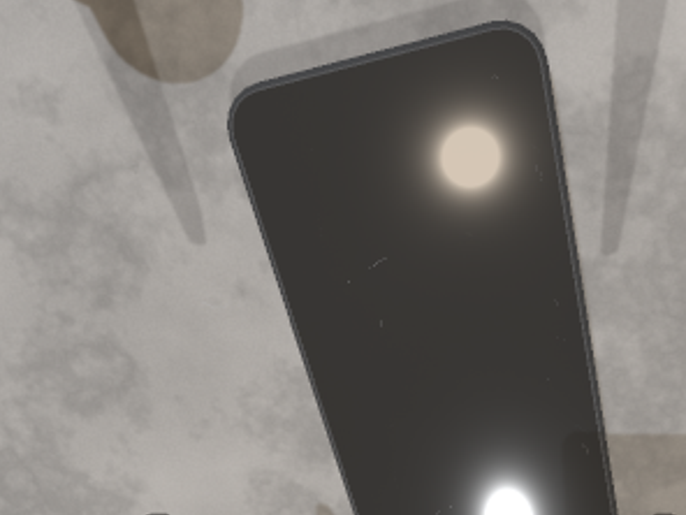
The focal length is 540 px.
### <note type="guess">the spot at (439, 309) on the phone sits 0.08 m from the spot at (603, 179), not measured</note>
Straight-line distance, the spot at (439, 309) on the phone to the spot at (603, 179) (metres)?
0.05 m

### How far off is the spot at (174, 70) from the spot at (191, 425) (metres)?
0.1 m

